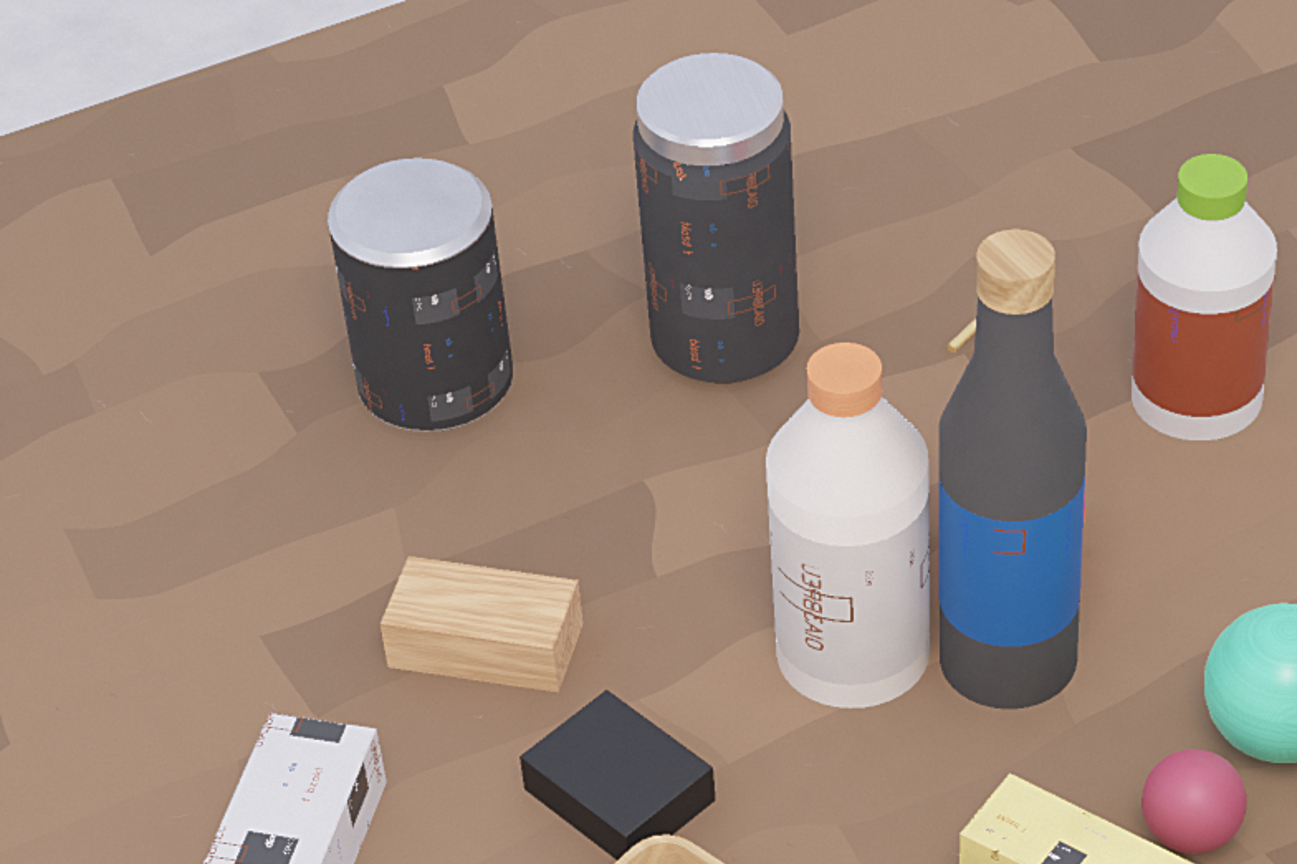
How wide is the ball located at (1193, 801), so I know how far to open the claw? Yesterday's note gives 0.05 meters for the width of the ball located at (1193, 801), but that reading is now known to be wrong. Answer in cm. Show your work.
Depth ≈ 135.7 cm
Edges: (1142, 801), (1246, 801)
Apparent span = 1246 - 1142 = 104 px
Focal length ≈ 3350 px
Real span = depth × apparent span / focal length = 135.7 × 104 / 3350 = 4.2 cm
